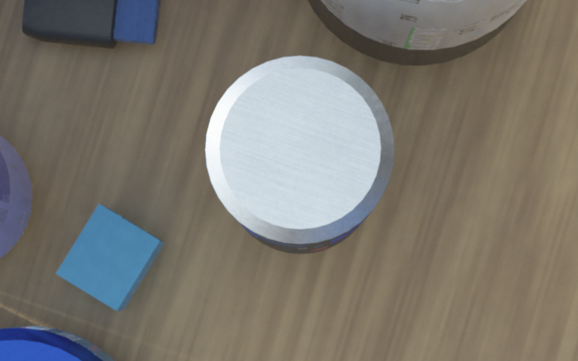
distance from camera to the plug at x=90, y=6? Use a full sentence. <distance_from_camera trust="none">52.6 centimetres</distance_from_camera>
The z-distance from the camera to the plug at x=90, y=6 is 58.7 centimetres.

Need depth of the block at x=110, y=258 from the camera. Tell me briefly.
The block at x=110, y=258 sits 57.5 centimetres from the camera.

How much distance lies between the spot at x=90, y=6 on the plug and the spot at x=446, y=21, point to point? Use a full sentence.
From the spot at x=90, y=6 on the plug to the spot at x=446, y=21 it is 14.6 centimetres.

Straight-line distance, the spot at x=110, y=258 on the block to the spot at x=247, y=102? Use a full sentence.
The 3D distance between the spot at x=110, y=258 on the block and the spot at x=247, y=102 comes to 13 centimetres.

